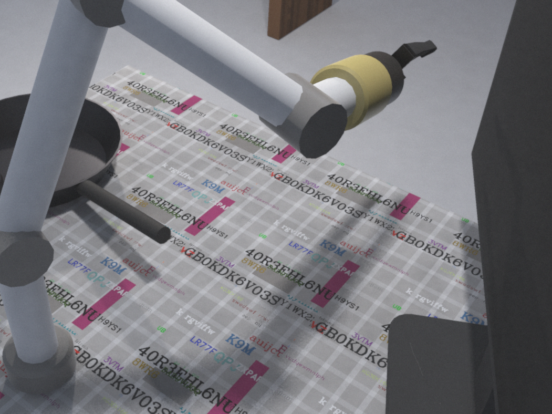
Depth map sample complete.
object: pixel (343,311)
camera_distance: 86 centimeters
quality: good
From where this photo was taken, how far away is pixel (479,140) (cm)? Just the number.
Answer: 88.5
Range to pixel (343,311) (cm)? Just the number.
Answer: 86
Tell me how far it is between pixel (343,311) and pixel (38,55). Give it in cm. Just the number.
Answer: 199.3
